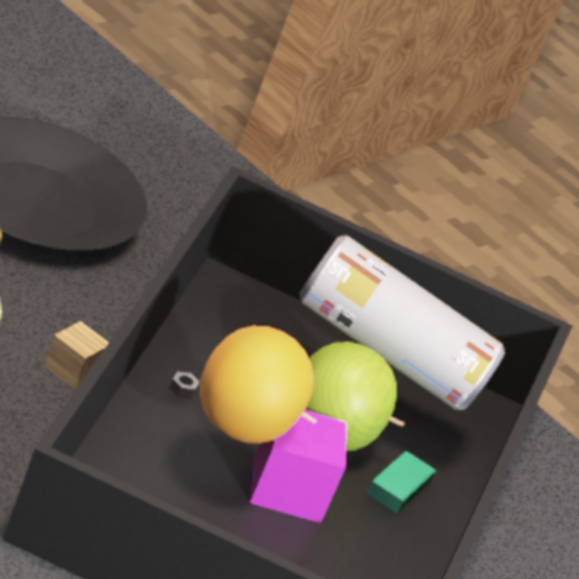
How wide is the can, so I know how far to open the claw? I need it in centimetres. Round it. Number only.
5
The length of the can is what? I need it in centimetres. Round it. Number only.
13
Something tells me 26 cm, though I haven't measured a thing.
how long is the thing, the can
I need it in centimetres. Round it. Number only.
13
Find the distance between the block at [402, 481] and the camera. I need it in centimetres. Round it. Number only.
196
